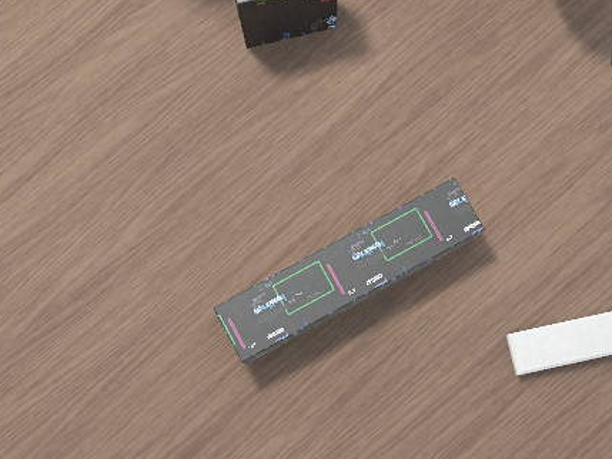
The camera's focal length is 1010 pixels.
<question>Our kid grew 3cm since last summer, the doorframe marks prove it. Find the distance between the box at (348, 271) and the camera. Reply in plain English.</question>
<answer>The depth is 70.1cm.</answer>
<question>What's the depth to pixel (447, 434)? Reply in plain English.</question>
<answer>Looks like 72cm.</answer>
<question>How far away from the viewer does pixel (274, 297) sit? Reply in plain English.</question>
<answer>Maybe 69.9cm.</answer>
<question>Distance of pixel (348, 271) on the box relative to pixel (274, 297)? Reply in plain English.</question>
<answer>Straight line: 5.5cm.</answer>
